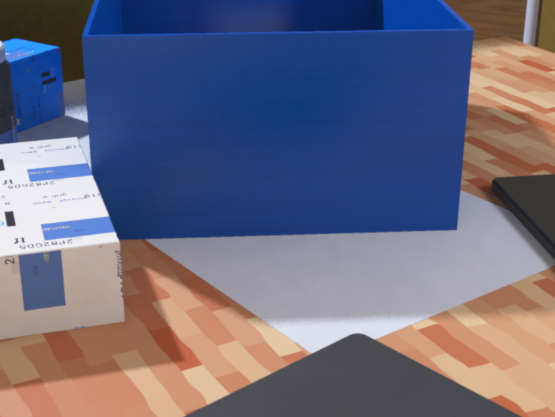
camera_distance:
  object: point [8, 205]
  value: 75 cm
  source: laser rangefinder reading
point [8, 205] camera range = 75 cm
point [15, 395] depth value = 63.8 cm
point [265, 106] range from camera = 80.7 cm
